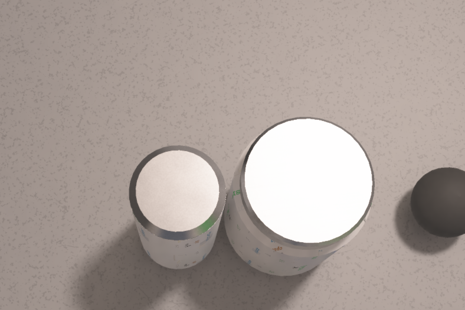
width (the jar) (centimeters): 8
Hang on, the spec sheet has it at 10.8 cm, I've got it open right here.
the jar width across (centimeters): 10.8
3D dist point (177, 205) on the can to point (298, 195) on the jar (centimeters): 9.4
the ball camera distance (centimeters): 69.4
